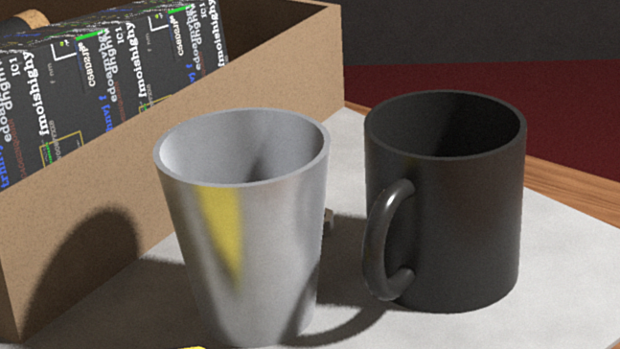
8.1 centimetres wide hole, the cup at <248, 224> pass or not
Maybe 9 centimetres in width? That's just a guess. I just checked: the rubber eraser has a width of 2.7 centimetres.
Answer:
yes
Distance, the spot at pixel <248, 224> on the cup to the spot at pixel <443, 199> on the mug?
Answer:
Roughly 9.1 centimetres in a straight line.
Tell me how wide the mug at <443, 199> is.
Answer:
The mug at <443, 199>: about 7.5 centimetres.
